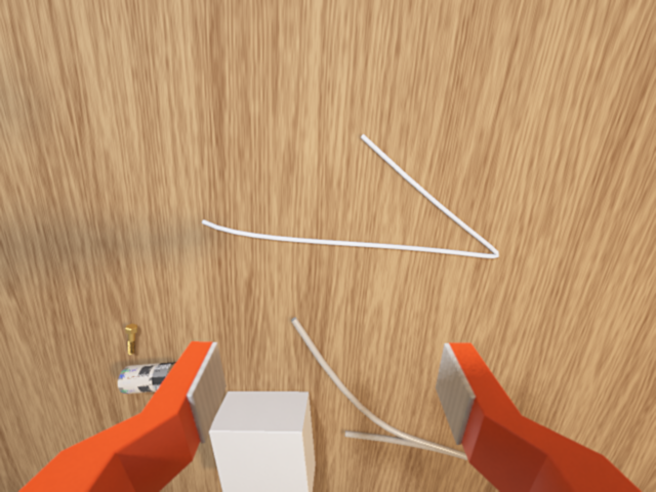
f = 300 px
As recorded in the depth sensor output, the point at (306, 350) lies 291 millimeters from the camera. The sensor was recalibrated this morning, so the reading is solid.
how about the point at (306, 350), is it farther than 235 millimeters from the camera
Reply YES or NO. YES
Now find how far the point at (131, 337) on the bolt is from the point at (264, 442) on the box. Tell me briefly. It comes to 162 millimeters.
